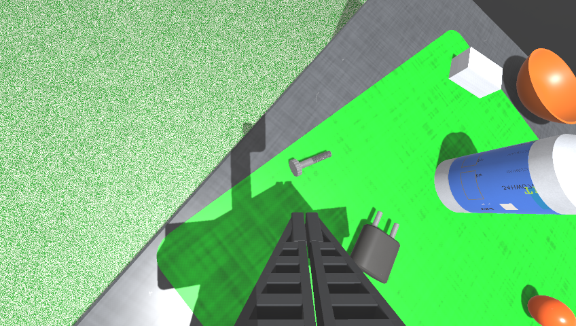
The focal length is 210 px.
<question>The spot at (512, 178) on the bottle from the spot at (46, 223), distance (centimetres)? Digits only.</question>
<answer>116.5</answer>
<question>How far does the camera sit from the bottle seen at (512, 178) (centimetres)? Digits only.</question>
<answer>16</answer>
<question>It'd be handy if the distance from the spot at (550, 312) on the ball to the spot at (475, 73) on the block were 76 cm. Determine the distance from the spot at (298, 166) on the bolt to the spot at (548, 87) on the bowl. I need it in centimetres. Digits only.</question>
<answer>40.8</answer>
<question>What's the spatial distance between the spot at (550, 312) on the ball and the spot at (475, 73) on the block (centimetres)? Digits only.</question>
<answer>24.9</answer>
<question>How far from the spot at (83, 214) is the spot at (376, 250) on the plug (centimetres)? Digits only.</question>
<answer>100.5</answer>
